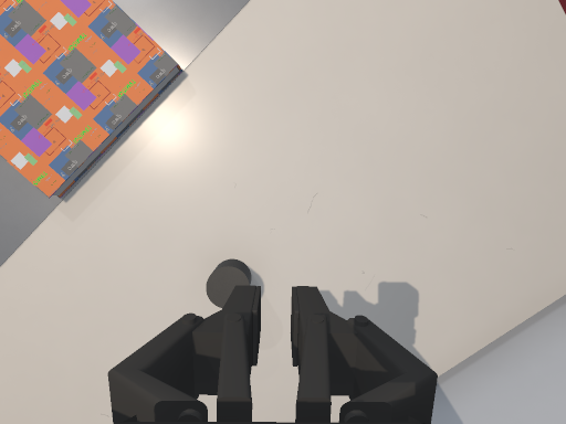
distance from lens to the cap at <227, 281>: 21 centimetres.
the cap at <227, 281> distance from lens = 21 centimetres.
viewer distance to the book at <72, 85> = 21.1 centimetres.
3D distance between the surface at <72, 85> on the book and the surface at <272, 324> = 25.7 centimetres.
